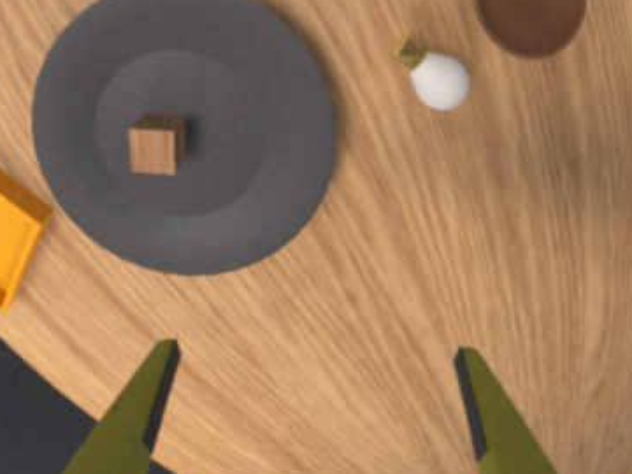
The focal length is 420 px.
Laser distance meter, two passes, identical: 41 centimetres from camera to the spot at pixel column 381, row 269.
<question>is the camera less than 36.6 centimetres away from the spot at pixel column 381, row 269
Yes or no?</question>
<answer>No</answer>
